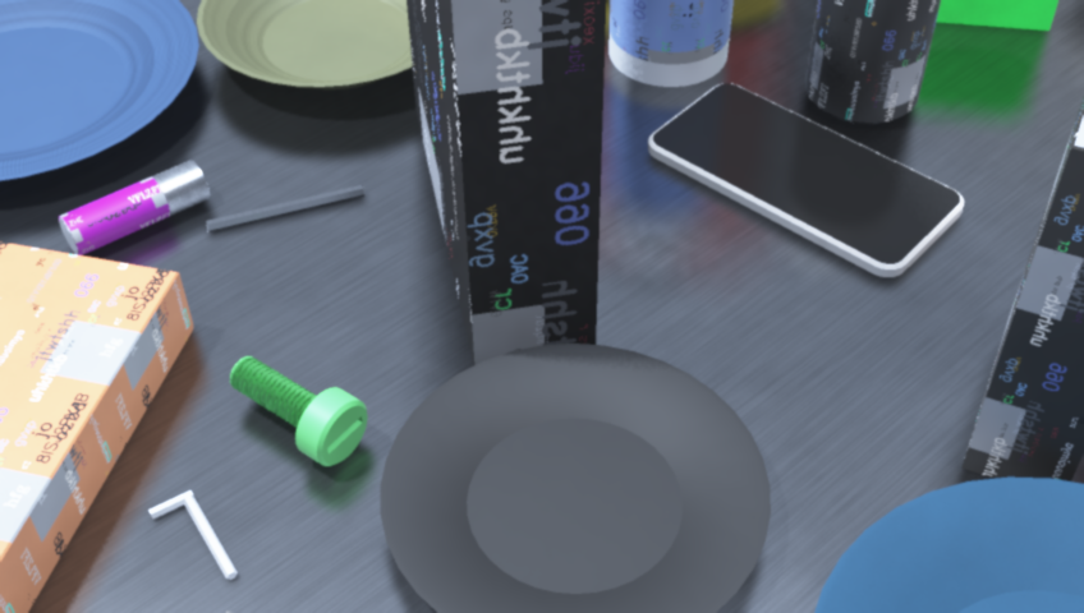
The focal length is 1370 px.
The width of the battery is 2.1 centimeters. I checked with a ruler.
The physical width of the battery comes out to 2.1 centimeters.
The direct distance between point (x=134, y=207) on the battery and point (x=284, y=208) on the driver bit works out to 7.6 centimeters.
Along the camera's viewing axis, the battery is 70.8 centimeters out.
